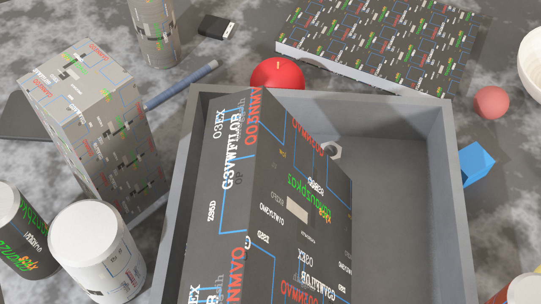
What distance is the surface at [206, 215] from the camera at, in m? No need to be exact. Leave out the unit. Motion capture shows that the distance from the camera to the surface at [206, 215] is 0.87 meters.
0.87

